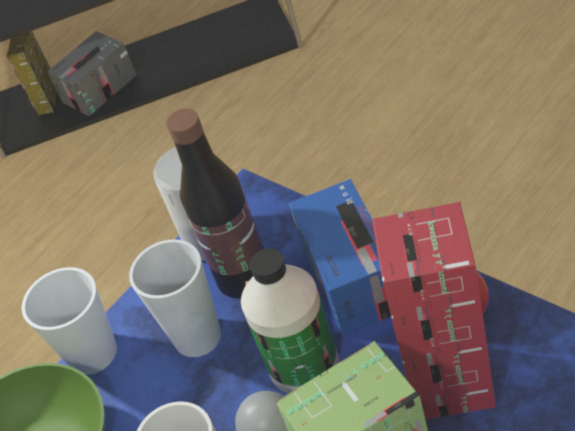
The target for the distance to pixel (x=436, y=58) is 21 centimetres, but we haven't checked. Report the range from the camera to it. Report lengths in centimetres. 222.2 centimetres
